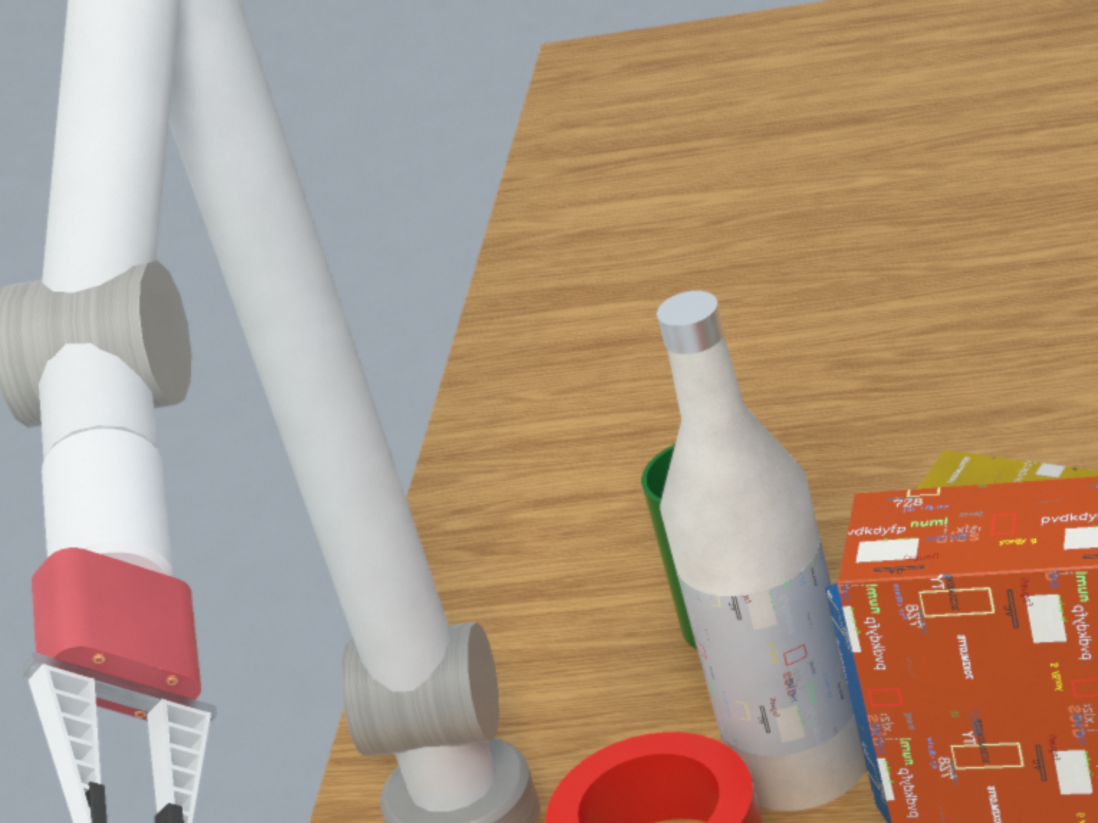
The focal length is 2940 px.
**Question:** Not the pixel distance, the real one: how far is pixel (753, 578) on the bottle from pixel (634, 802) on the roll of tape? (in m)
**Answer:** 0.17 meters

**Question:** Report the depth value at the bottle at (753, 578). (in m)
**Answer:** 1.48 meters

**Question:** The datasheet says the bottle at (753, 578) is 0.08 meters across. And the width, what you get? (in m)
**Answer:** 0.08 meters

